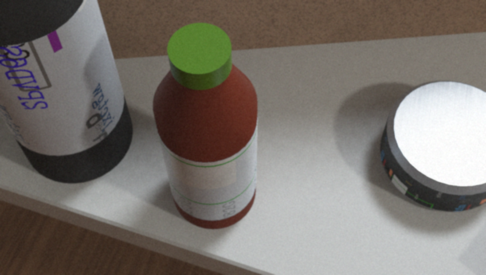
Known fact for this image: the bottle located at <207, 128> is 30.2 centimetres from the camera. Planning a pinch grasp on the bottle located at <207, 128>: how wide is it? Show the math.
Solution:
Distance from the camera ≈ 30.2 cm (from the question)
Edges: (156, 126), (257, 126)
Span in pixels = 257 − 156 = 101 px
Focal length ≈ 670 px
Actual span = distance from the camera × span in pixels / focal length = 30.2 × 101 / 670 = 4.6 cm
